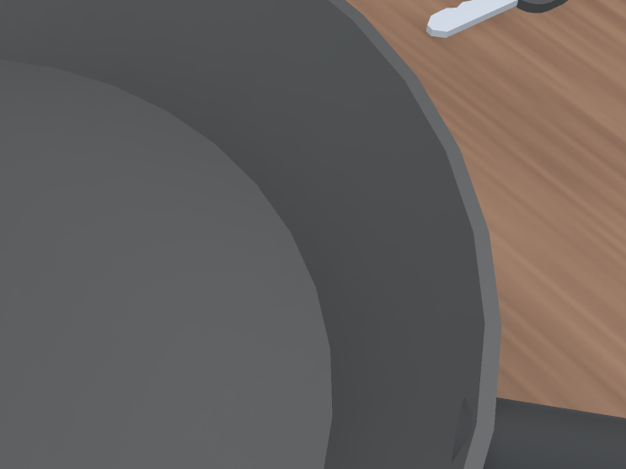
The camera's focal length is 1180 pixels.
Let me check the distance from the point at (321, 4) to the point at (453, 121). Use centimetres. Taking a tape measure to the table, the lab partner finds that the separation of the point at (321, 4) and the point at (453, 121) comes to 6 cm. I get 6 cm.
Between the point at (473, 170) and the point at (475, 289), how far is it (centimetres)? I get 8.3 cm.
